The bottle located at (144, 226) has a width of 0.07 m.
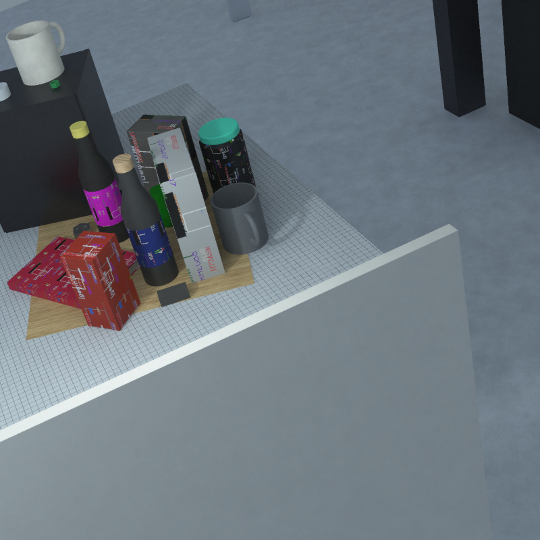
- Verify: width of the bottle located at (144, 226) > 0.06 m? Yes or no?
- yes
